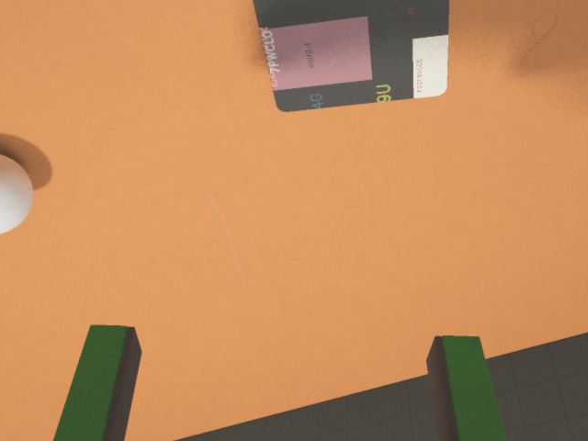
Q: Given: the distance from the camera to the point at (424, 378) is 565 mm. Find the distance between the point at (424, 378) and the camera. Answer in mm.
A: The point at (424, 378) sits 565 mm from the camera.
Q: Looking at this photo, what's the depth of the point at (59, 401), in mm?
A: In camera coordinates, the point at (59, 401) has a depth of 378 mm.
